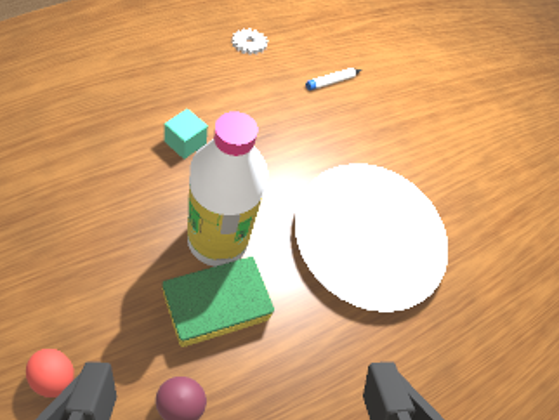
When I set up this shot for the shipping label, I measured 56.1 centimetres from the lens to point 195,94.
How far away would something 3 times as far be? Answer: 168.3 centimetres
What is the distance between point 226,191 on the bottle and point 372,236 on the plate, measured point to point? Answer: 21.1 centimetres
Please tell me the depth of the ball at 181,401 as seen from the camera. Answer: 34.3 centimetres
